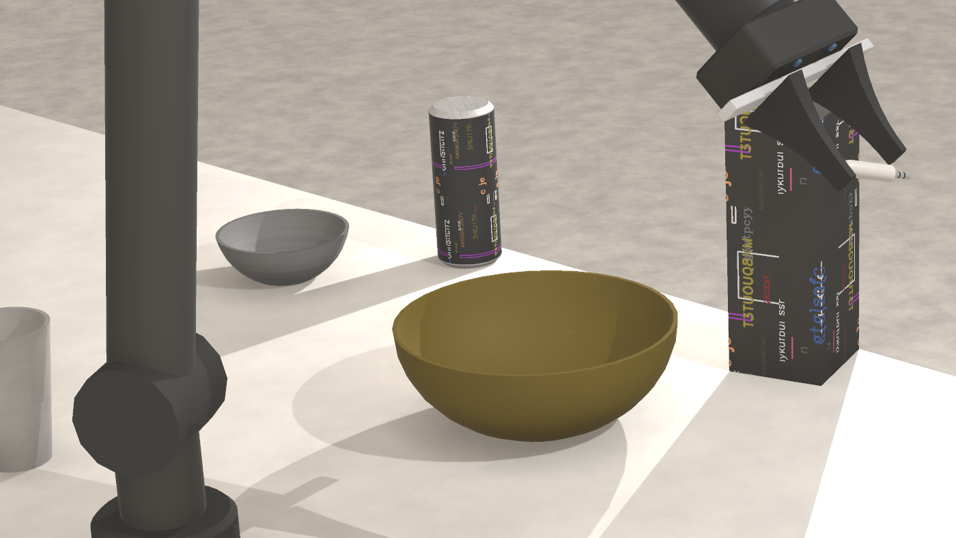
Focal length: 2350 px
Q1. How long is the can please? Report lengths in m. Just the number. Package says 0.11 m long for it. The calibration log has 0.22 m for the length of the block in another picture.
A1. 0.11

